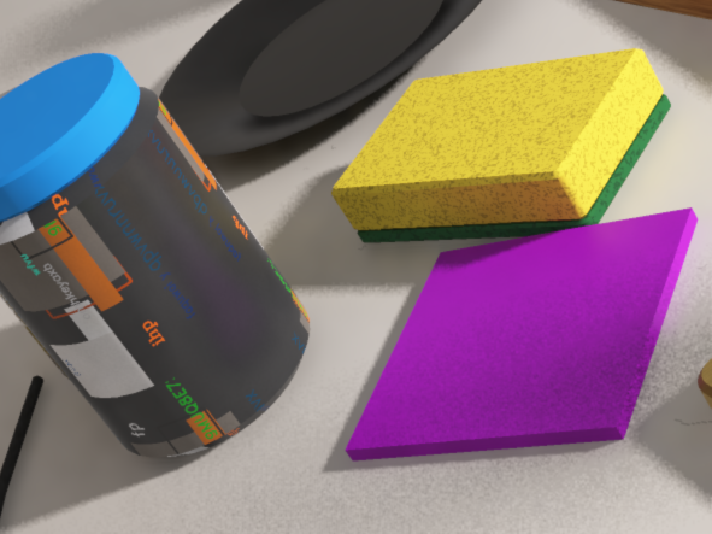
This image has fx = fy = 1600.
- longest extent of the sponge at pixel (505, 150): 120 mm.
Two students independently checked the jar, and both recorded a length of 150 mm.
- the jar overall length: 150 mm.
